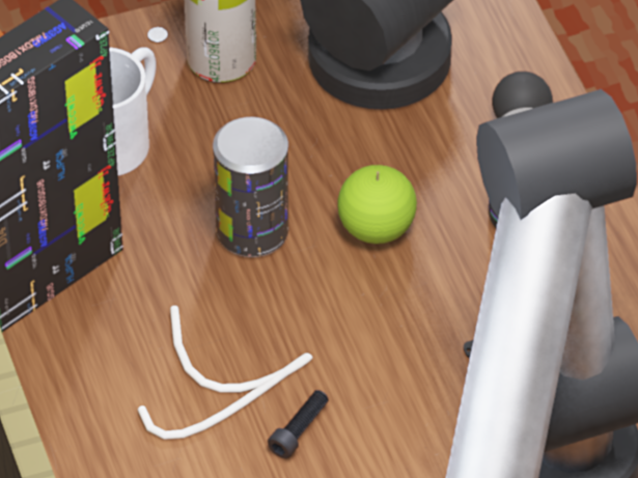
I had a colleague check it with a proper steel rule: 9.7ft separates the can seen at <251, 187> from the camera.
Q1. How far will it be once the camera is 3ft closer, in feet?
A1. 6.7ft

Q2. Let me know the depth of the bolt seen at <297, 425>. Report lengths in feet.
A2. 9.5ft

